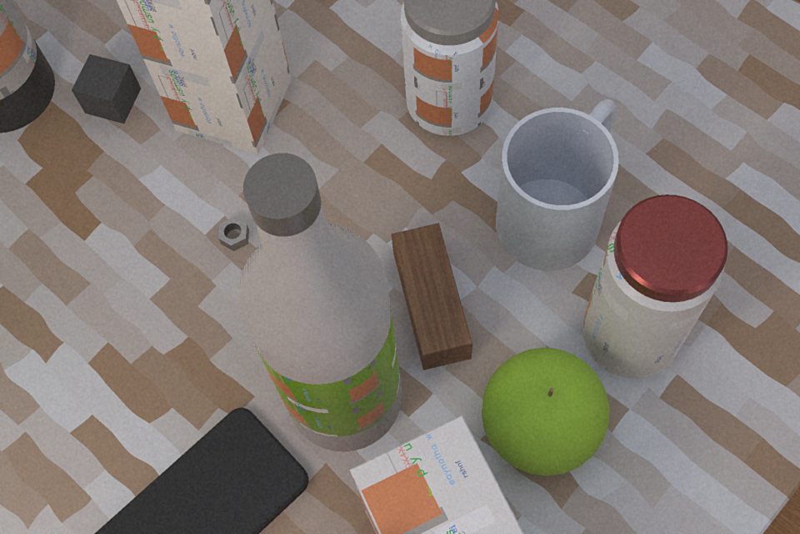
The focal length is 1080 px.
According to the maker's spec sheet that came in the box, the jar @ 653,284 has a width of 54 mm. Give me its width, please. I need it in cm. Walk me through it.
Real size = 5.4 cm (your figure)
So the width is 5.4 cm.
